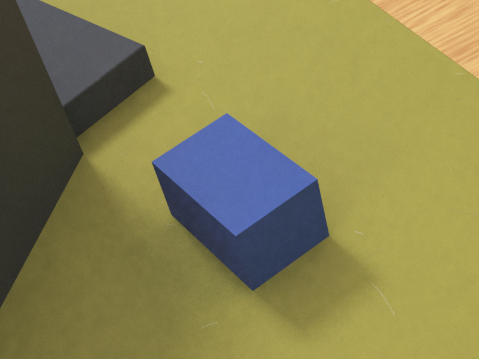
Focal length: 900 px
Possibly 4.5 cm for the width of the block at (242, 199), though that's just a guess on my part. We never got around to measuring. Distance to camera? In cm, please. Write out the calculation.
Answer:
Actual size ≈ 8.3 cm
Edge pixels: (184, 140), (304, 253)
Size in pixels = √((304 − 184)² + (253 − 140)²) = 165 px
Depth = focal length × actual size / size in pixels = 900 × 8.3 / 165 = 45.3 cm
